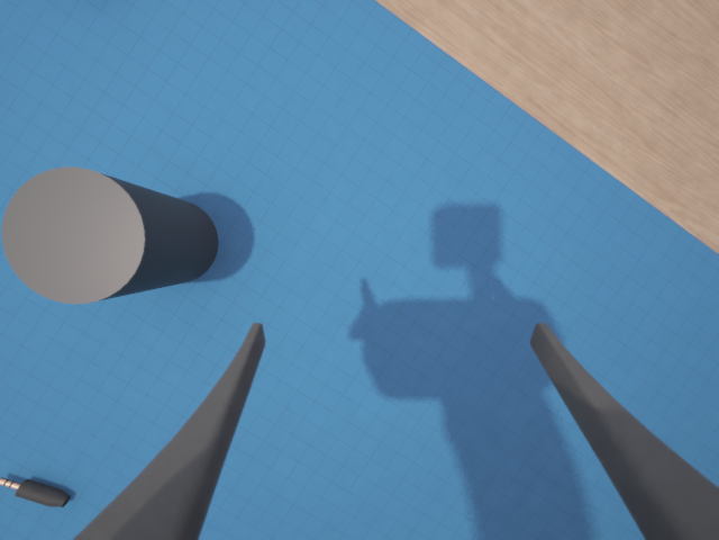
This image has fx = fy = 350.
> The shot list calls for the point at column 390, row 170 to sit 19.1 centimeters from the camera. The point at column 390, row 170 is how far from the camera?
22 centimeters or so.
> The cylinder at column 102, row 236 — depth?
I'd estimate 13.3 centimeters.
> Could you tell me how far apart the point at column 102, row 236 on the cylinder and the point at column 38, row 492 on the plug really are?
Just about 18.9 centimeters.
